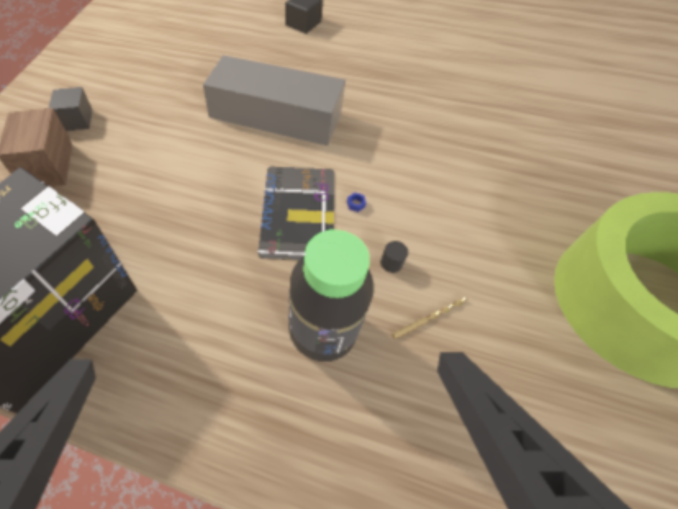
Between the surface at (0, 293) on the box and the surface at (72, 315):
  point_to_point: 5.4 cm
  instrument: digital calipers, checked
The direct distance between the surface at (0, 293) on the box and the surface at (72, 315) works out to 5.4 cm.
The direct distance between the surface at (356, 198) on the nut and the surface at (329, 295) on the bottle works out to 14.5 cm.
